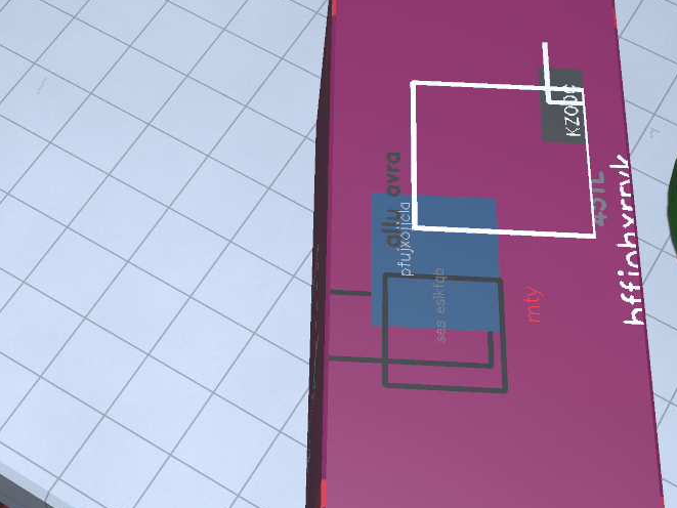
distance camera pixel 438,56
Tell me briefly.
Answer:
Maybe 0.299m.
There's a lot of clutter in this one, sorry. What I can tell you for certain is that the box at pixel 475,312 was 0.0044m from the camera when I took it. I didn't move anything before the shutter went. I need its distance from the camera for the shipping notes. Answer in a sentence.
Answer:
Roughly 0.271m. The 0.0044m figure must have the wrong number or unit.
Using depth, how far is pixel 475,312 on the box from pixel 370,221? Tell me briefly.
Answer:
approx 0.027m
